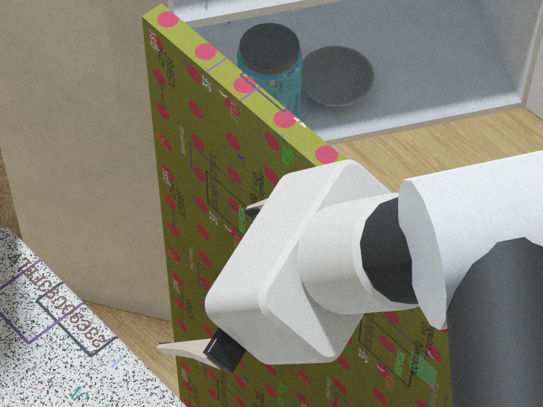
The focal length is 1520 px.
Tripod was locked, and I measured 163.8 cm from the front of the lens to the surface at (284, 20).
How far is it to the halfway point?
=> 81.9 cm
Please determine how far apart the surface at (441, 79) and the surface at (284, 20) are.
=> 18.3 cm
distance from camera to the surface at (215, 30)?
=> 162.9 cm
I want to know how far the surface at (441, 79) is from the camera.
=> 159.2 cm
